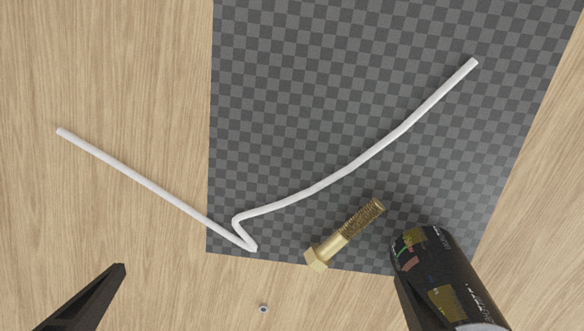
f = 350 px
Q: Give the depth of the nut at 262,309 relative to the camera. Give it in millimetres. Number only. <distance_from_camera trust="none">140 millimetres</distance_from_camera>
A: 394
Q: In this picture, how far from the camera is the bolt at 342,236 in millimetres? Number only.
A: 327
